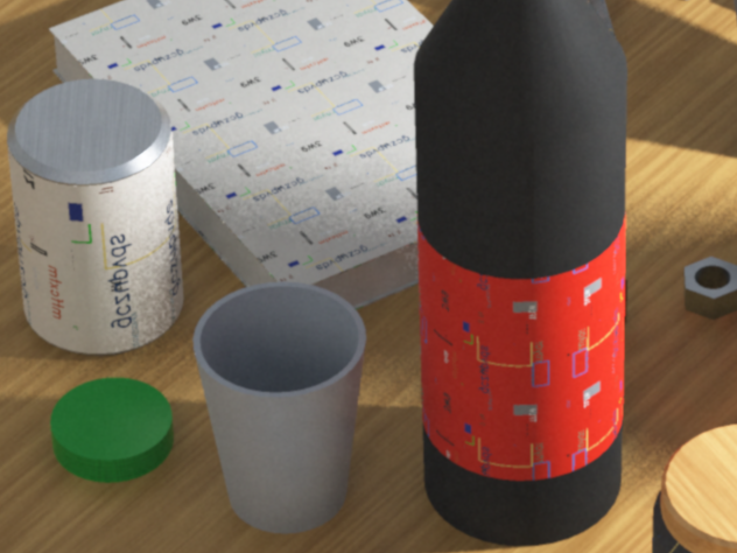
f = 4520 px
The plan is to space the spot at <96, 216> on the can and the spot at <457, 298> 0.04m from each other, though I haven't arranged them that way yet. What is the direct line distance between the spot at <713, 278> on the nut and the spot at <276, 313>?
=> 0.23m
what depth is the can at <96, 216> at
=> 2.02m
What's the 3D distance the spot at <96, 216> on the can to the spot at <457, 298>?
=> 0.2m
